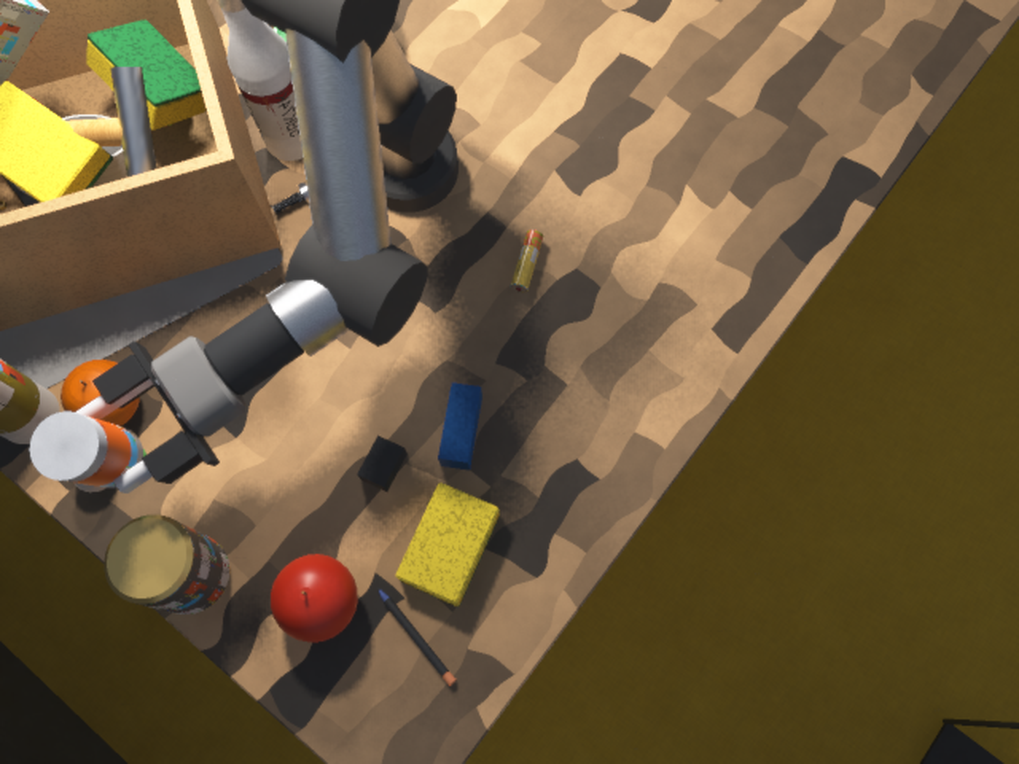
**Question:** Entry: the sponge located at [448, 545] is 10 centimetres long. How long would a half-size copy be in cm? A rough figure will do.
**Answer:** 5

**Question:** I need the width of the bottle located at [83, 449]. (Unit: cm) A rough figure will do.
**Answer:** 5

